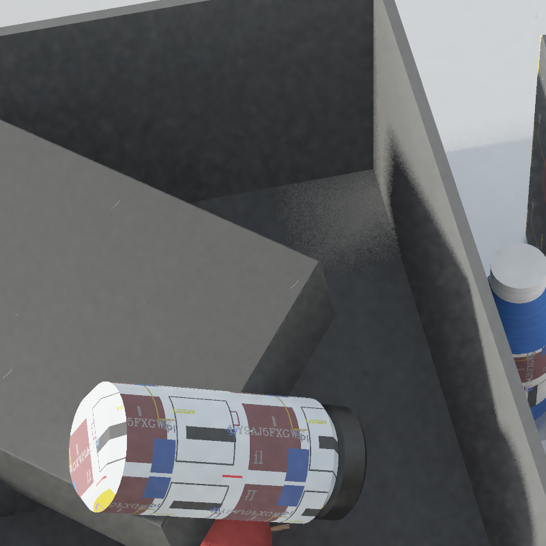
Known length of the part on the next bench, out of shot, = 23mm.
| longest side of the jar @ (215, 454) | 140mm |
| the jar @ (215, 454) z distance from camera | 1184mm |
